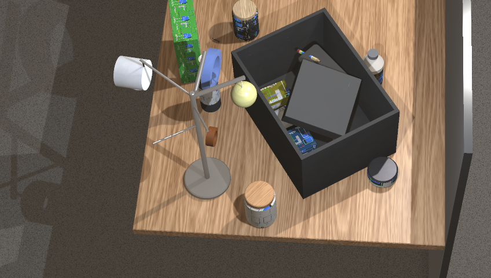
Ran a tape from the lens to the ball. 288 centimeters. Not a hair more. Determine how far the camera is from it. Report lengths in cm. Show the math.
Depth ≈ 288.0 cm (given)
There's nothing to calculate: the depth is 288.0 cm.
